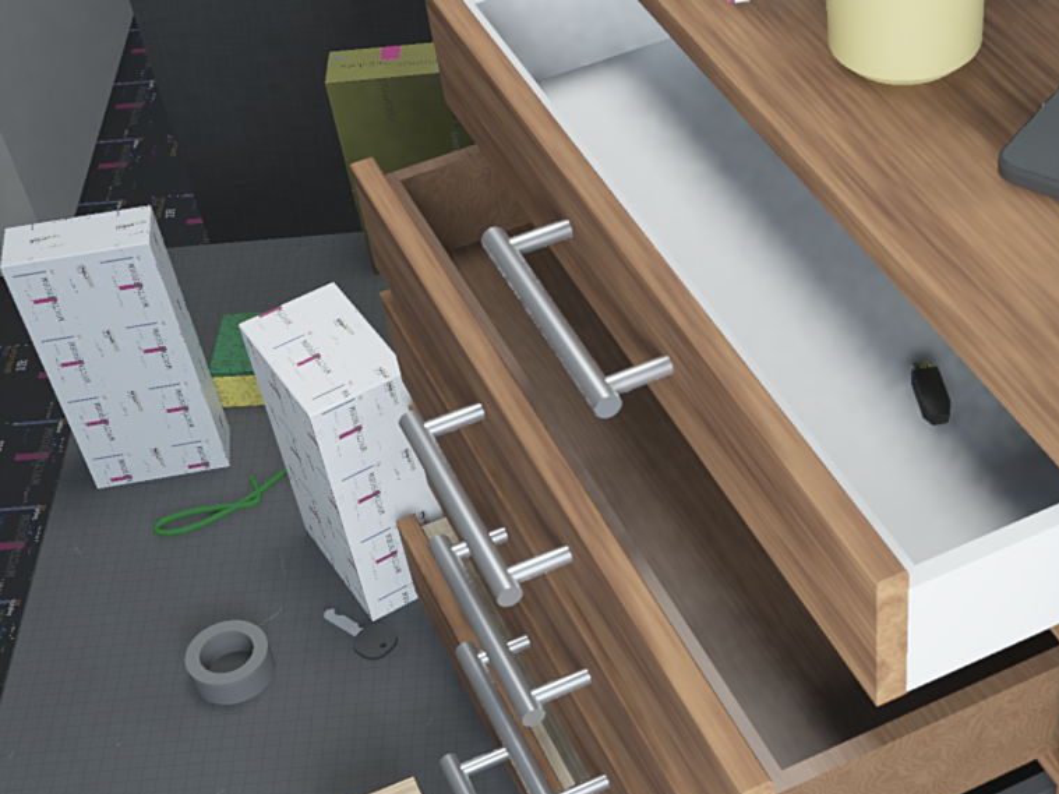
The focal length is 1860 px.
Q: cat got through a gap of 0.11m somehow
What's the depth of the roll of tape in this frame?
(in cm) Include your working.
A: Physical size ≈ 4.7 cm
Edges: (192, 677), (268, 647)
Size in the image = √((268 - 192)² + (677 - 647)²) = 82 px
Depth = focal length × physical size / size in the image = 1860 × 4.7 / 82 = 106.6 cm
